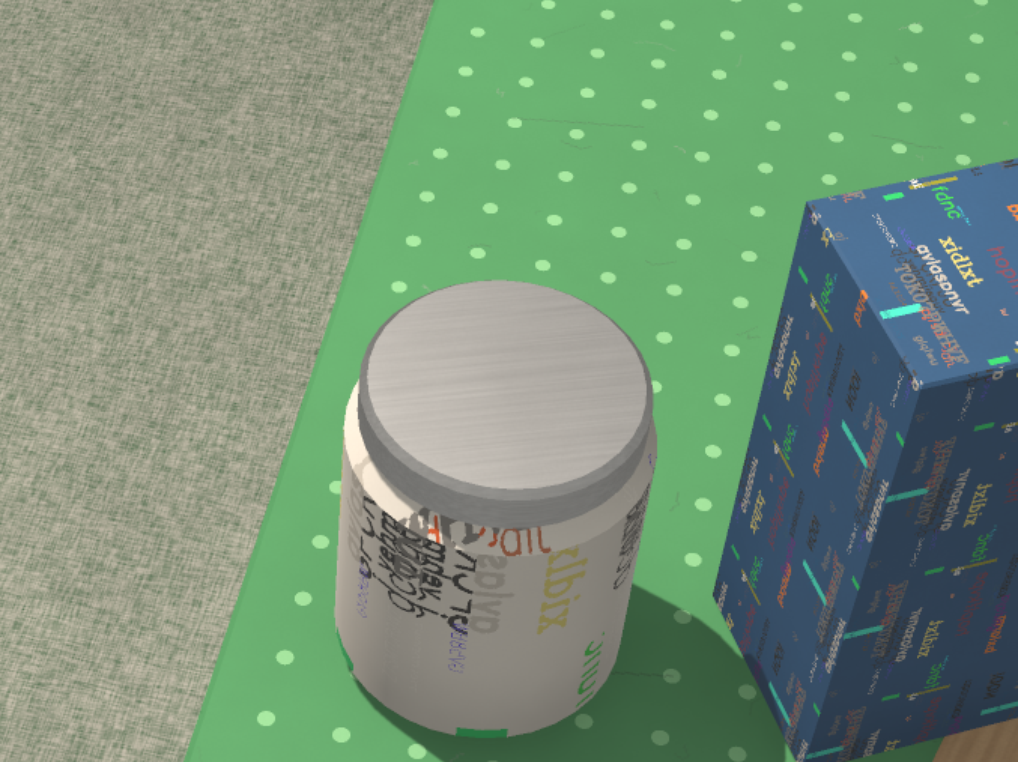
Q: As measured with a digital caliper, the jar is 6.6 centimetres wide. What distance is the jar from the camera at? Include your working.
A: Actual span = 6.6 cm, as given
Opposite edges: (340, 501), (644, 516)
Span in the image = sqrt((644 - 340)**2 + (516 - 501)**2) = 304 px
Focal length ~ 2530 px
Depth = focal length * actual span / span in the image = 2530 * 6.6 / 304 = 54.9 cm
